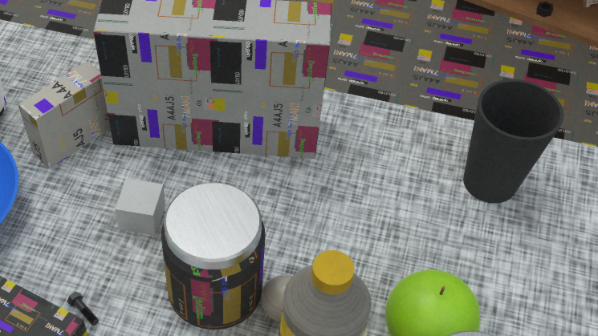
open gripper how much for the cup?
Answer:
6.7 cm.
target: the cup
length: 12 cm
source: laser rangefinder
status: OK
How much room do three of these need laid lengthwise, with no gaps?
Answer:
36 cm.
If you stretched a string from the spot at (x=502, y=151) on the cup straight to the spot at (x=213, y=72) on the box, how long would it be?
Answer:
27.7 cm.
